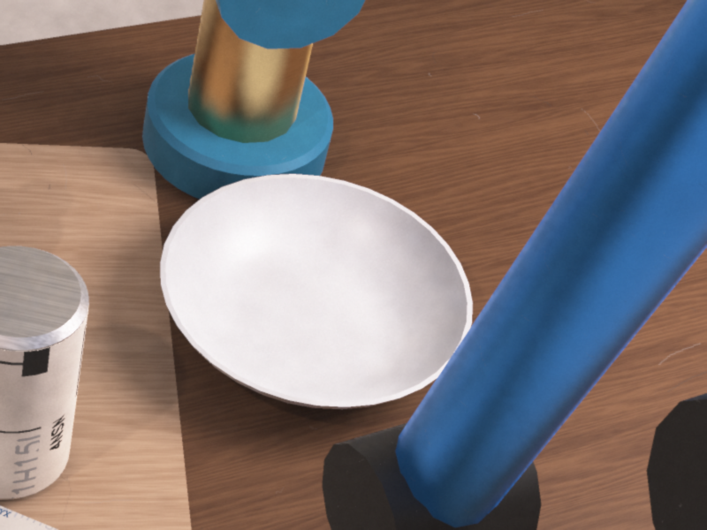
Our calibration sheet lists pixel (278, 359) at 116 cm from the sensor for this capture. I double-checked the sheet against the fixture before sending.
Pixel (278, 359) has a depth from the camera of 116 cm.
